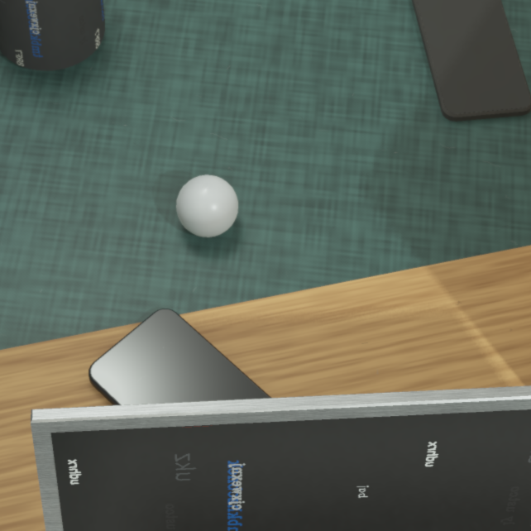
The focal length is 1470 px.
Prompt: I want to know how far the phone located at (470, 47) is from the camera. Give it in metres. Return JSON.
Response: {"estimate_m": 1.118}

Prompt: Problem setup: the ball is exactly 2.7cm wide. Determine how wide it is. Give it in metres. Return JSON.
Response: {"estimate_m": 0.027}

